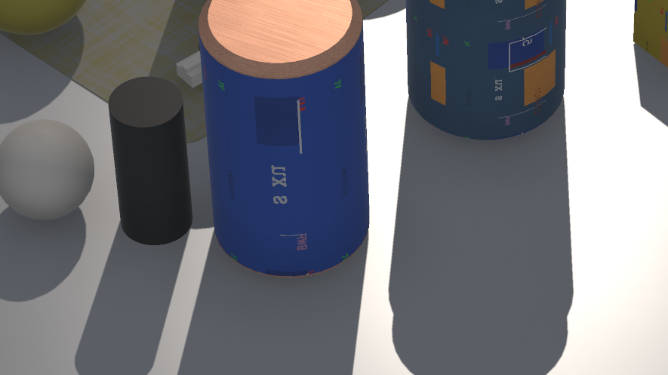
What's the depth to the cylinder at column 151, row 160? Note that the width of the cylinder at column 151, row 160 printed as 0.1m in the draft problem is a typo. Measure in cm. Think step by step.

Actual size ≈ 3.0 cm
Edges: (115, 164), (187, 157)
Size in pixels = √((187 - 115)² + (164 - 157)²) = 72 px
Focal length ≈ 3480 px
Distance = focal length × actual size / size in pixels = 3480 × 3.0 / 72 = 145.0 cm
